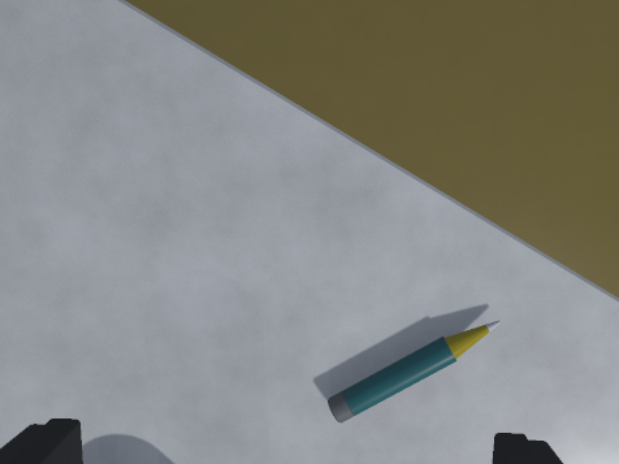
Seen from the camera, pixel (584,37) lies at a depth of 47.8 inches.
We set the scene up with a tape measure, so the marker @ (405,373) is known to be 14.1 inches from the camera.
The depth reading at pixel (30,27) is 13.8 inches.
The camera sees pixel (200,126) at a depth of 14 inches.
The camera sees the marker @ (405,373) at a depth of 14.1 inches.
